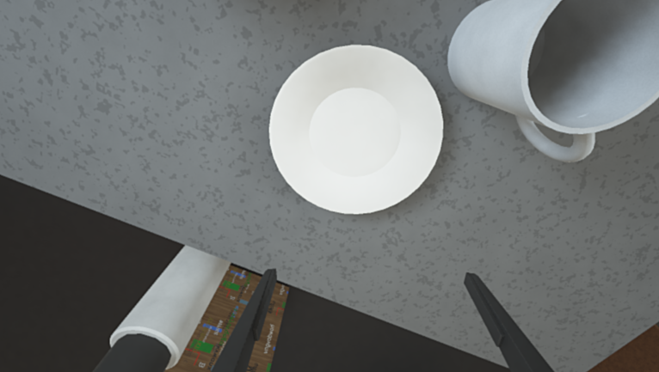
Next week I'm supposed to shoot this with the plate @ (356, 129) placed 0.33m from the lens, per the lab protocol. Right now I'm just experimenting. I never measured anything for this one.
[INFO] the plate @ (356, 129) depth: 0.25m.
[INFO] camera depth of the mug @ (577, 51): 0.18m.
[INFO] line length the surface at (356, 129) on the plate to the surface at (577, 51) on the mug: 0.17m.
